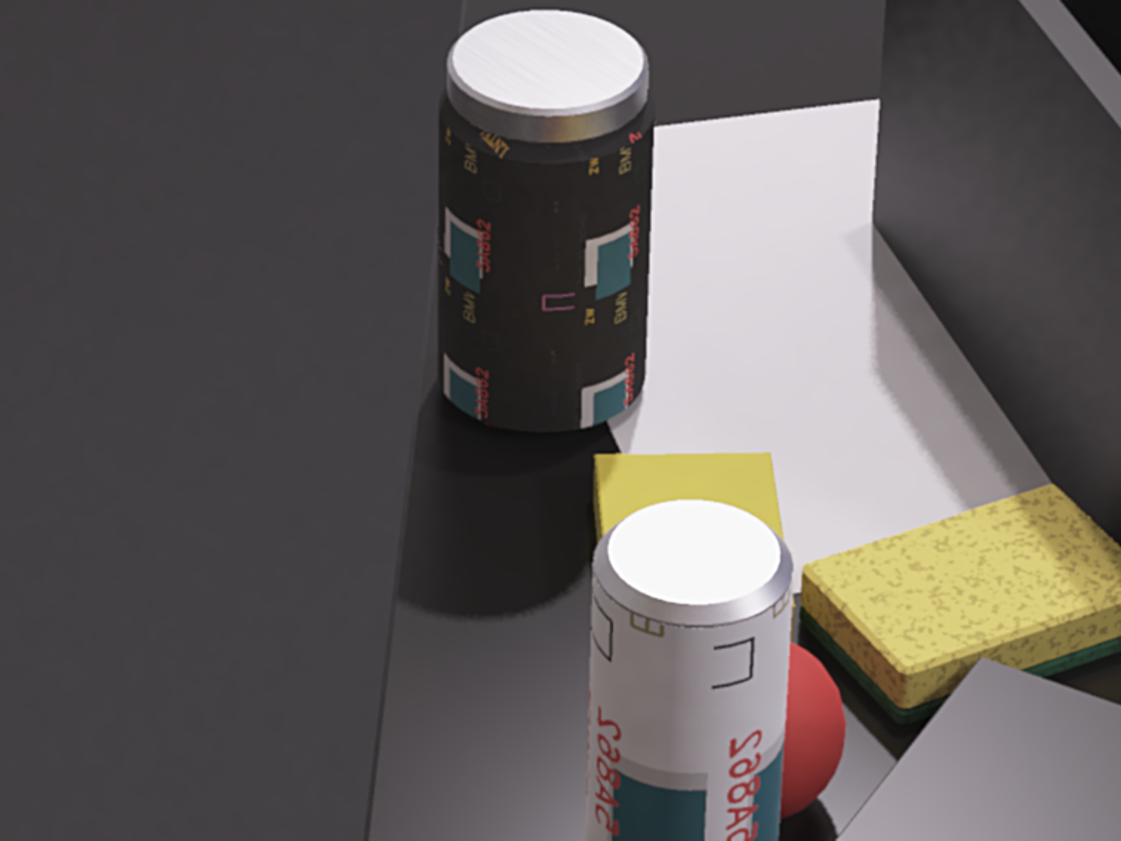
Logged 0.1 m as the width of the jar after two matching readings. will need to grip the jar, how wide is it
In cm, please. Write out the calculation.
Physical size = 10.0 cm (from the question)
So the width is 10.0 cm.
